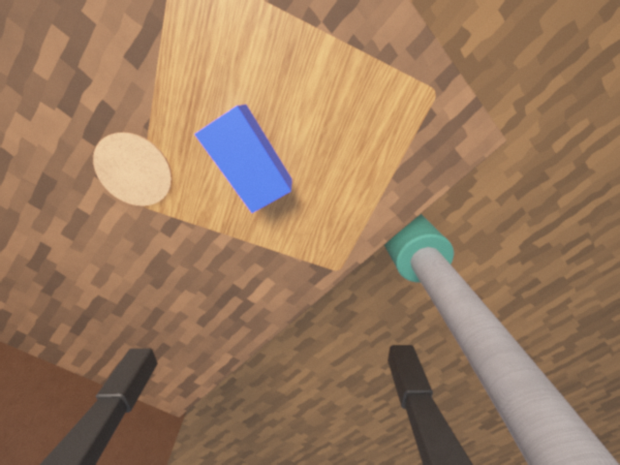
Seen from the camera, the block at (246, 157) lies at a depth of 0.313 metres.
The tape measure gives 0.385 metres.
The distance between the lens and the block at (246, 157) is 0.385 metres.
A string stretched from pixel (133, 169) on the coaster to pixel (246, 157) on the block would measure 0.214 metres.
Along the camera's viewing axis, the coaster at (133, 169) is 0.45 metres out.
